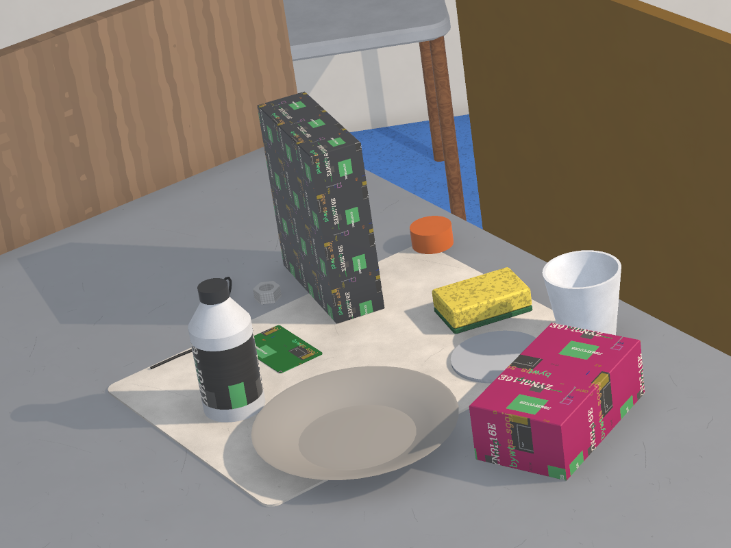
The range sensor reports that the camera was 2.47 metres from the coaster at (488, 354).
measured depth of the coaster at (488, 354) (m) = 2.47
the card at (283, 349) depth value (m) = 2.54
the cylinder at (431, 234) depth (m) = 2.68
